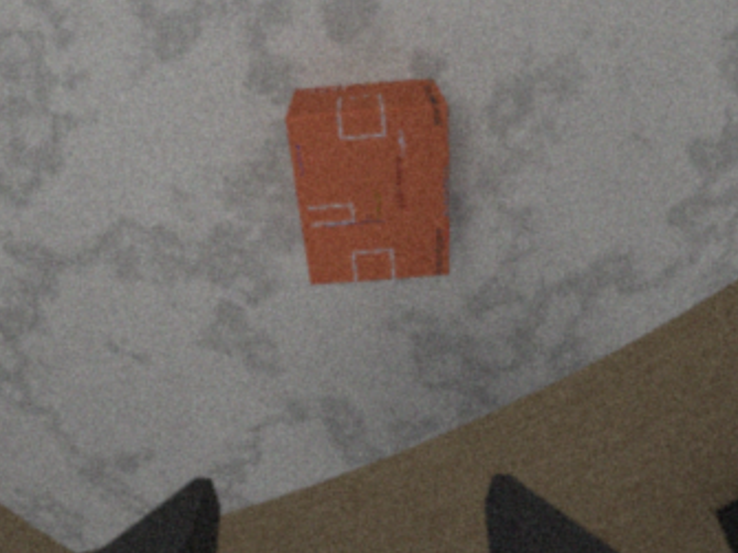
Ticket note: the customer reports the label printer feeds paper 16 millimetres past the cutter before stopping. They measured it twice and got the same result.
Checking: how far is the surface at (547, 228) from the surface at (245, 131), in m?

About 0.126m

